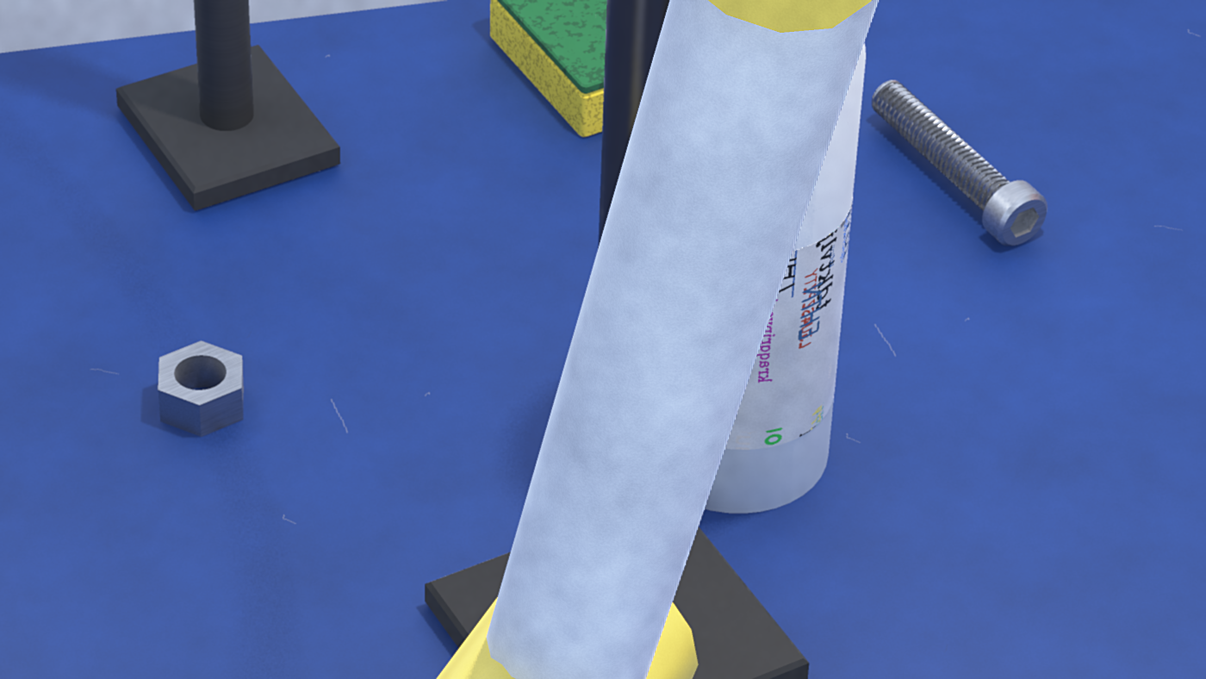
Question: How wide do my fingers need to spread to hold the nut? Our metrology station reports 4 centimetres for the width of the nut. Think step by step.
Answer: Actual span ~ 4.0 cm (from the question)
There's nothing to calculate: the width is 4.0 cm.
